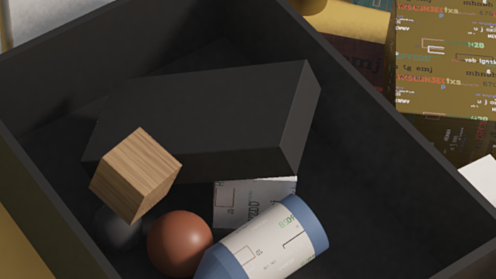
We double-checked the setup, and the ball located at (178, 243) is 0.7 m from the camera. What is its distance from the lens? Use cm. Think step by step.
Distance from the camera ≈ 70.0 cm (your figure)
So the depth is 70.0 cm.
